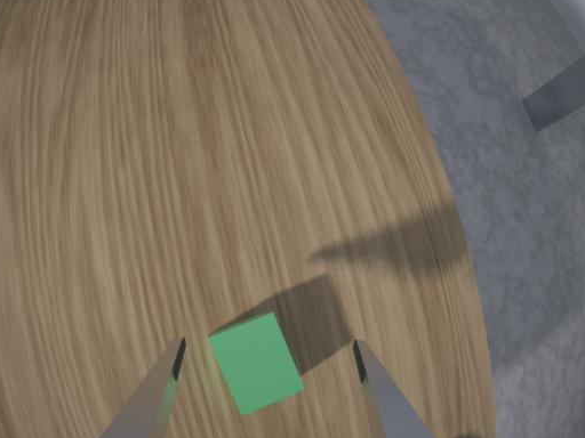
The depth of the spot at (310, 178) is 0.17m.
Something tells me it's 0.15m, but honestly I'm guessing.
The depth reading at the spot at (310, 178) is 0.17m.
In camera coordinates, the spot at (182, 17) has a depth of 0.18m.
